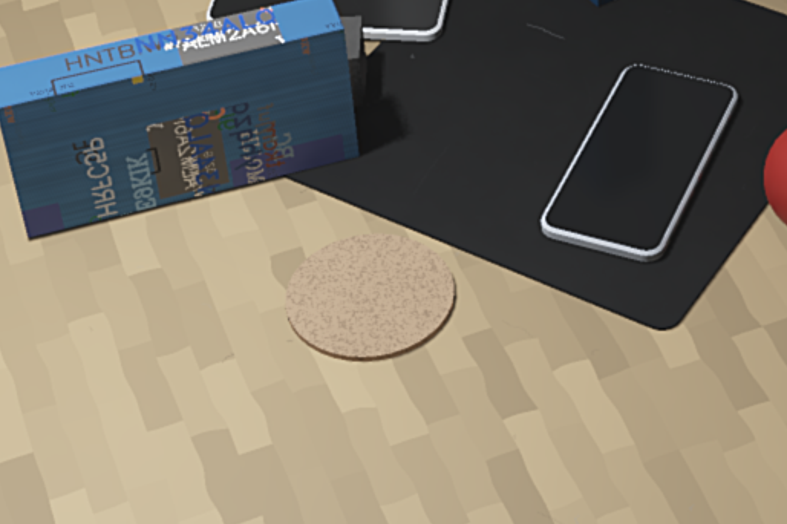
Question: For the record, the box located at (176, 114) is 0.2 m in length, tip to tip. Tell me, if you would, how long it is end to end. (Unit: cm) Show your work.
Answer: Actual size = 20.0 cm (as stated)
No estimate is needed, so the answer is 20.0 cm.
